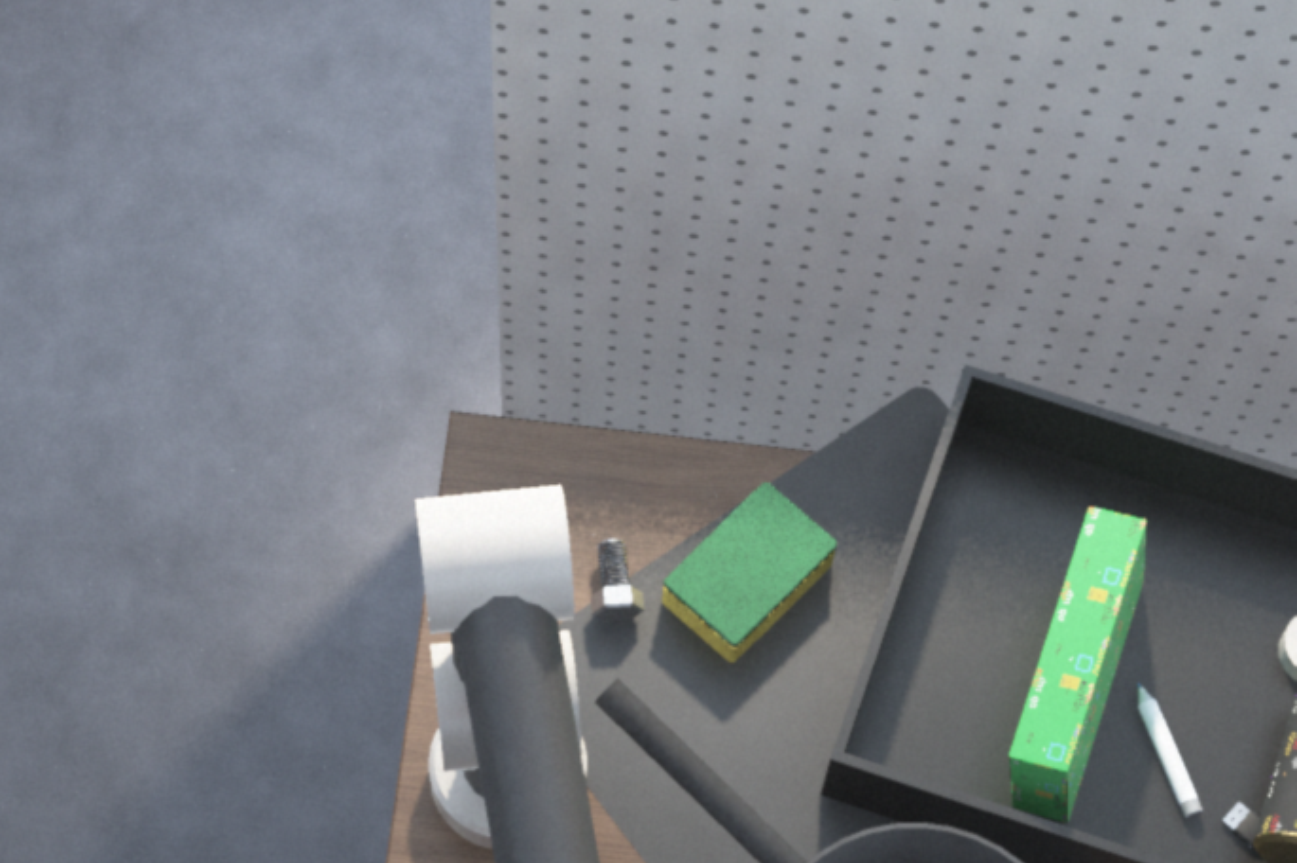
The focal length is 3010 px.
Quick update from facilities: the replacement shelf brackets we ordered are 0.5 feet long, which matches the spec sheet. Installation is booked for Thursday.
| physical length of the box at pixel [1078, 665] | 0.7 feet. |
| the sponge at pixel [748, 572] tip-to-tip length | 0.4 feet. |
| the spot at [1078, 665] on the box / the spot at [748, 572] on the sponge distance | 0.8 feet. |
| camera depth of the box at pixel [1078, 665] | 6.4 feet. |
